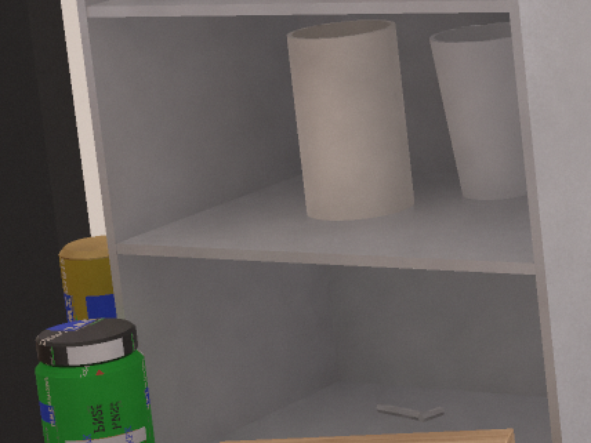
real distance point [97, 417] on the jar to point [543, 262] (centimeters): 29
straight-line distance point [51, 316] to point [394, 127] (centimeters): 177
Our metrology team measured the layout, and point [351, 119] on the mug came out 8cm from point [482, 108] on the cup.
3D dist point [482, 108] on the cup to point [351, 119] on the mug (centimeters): 8
